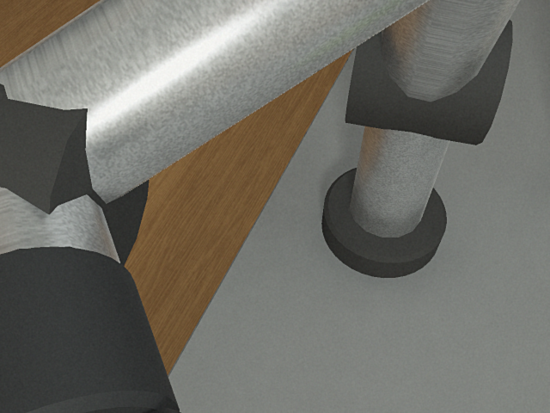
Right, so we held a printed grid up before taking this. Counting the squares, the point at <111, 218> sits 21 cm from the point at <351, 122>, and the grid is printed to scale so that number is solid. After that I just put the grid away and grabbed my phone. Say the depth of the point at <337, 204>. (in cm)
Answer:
49.4
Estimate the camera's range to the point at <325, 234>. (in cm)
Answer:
50
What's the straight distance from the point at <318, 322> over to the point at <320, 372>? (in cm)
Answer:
4.2
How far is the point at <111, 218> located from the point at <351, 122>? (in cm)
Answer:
21
